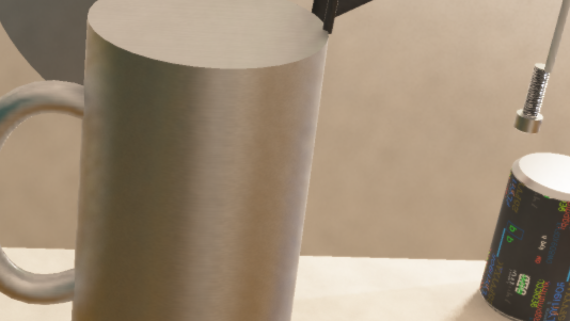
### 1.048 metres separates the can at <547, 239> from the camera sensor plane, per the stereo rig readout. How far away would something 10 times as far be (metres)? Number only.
10.48

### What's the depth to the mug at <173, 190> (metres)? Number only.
0.409

